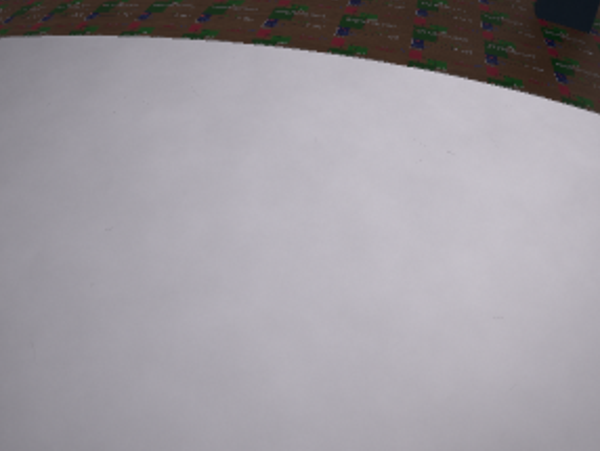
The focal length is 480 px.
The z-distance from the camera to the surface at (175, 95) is 42.2 centimetres.
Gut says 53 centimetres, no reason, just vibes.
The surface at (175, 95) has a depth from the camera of 42.2 centimetres.
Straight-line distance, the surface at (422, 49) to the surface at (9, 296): 183.3 centimetres.
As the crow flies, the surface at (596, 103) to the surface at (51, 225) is 196.6 centimetres.
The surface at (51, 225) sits 32.7 centimetres from the camera.
